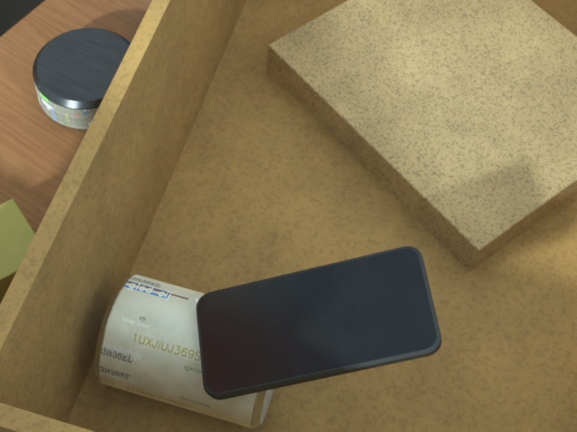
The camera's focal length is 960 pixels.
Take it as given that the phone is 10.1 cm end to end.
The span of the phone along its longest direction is 10.1 cm.
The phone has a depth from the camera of 40.1 cm.
